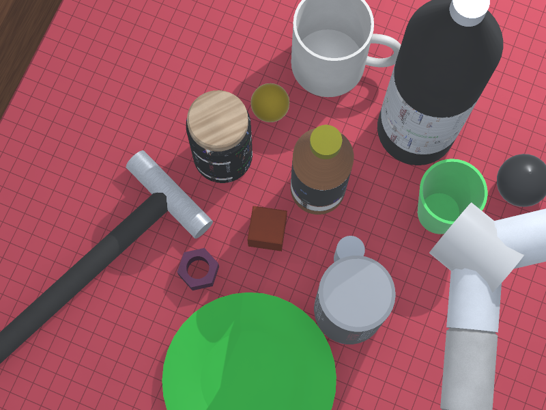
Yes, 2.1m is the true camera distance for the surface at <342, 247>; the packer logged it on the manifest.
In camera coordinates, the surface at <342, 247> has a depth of 2.1m.
